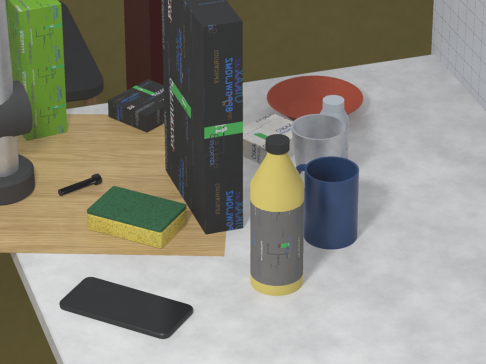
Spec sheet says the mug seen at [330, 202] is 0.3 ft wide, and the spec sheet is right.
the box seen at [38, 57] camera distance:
12.8 ft
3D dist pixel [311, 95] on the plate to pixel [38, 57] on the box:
1.8 ft
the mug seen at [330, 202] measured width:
0.3 ft
